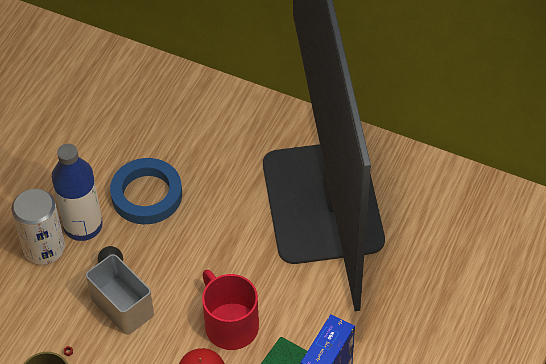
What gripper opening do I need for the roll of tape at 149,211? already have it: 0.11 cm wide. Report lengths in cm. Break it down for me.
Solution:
0.11 cm can't be right, so I'll go by the picture.
Distance from the camera ≈ 230.9 cm
Edge pixels: (111, 196), (180, 185)
Size in the image = √((180 - 111)² + (196 - 185)²) = 70 px
Focal length ≈ 1450 px
Real size = distance from the camera × size in the image / focal length = 230.9 × 70 / 1450 = 11.1 cm
